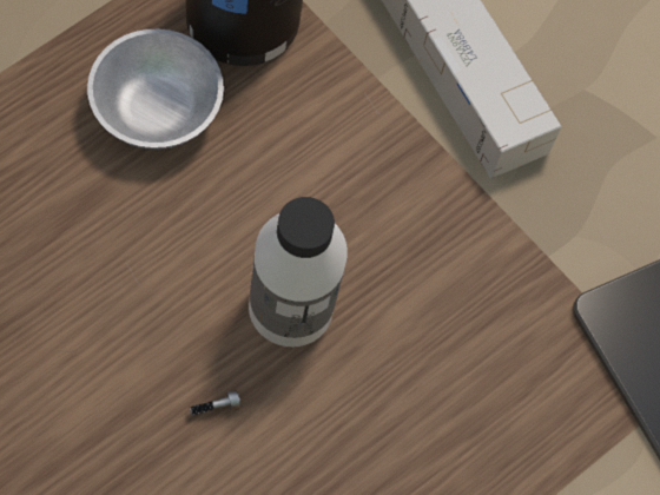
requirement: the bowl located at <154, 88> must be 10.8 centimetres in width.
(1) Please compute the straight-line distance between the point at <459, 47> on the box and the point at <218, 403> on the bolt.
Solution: ~26.8 centimetres.
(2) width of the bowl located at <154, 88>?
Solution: ~8.2 centimetres.
